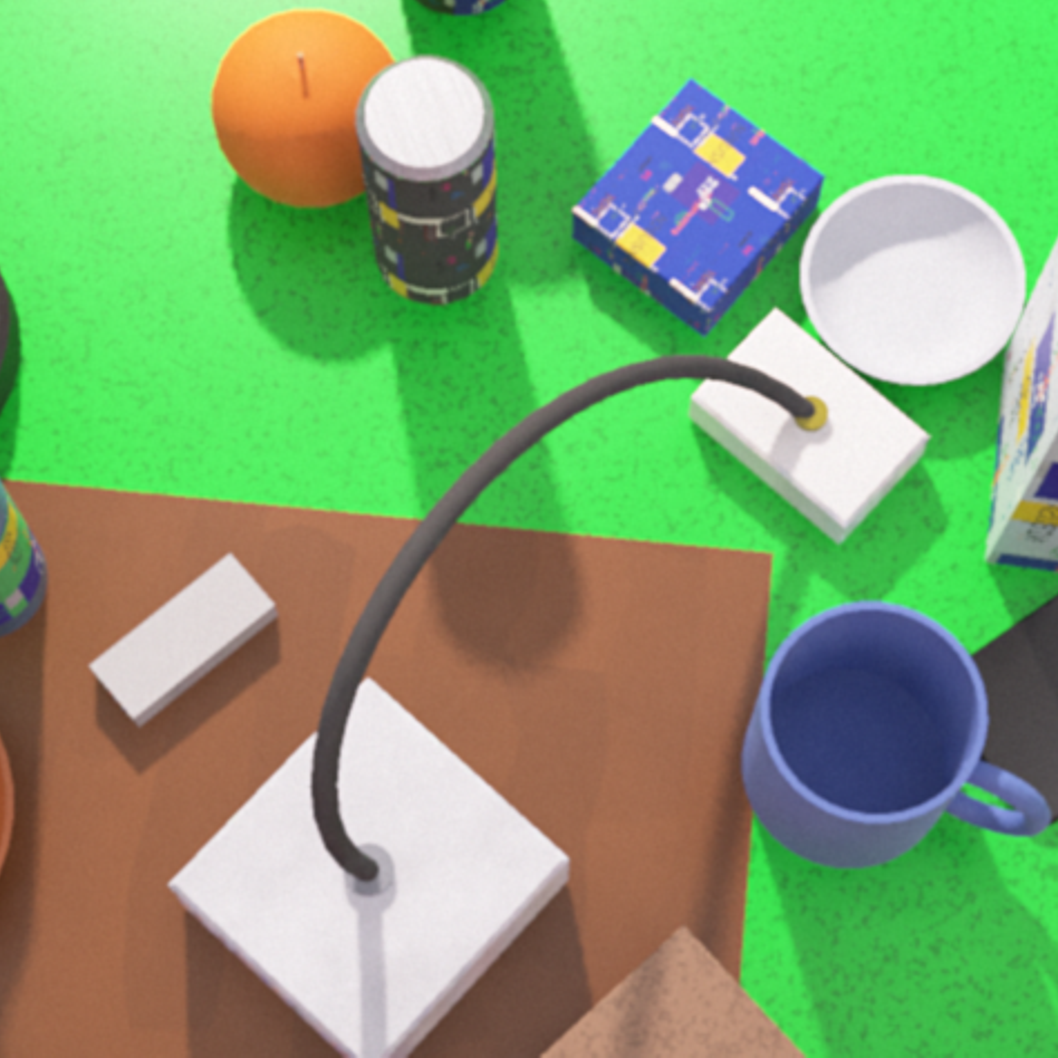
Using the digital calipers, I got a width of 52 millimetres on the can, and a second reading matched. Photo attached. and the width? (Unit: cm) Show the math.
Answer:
Physical size = 5.2 cm (as stated)
Answer: 5.2 cm
